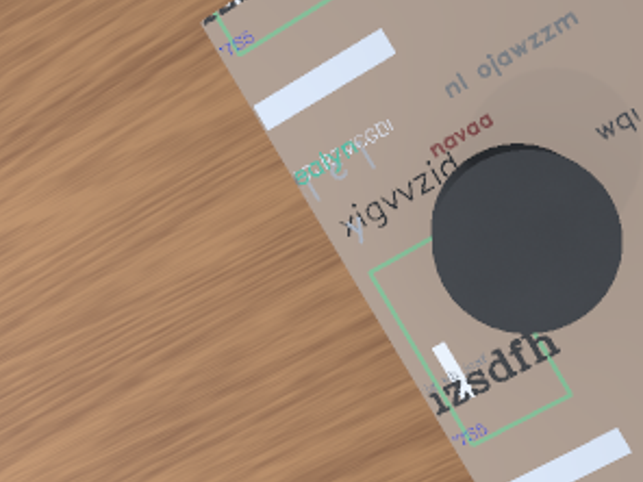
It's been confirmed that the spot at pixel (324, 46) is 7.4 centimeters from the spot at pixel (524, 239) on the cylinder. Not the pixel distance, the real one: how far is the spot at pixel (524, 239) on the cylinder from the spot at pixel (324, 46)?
From what you told me, 7.4 centimeters.
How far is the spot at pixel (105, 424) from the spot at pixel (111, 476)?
It comes to 1.9 centimeters.
